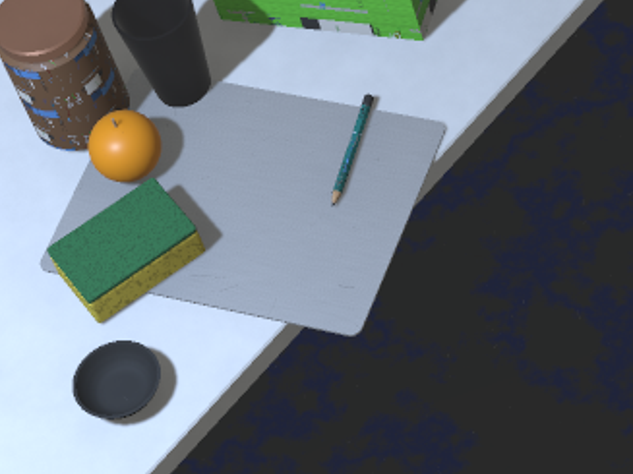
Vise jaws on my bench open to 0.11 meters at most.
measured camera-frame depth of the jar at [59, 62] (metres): 2.68
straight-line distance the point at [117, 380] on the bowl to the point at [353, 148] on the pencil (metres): 0.29
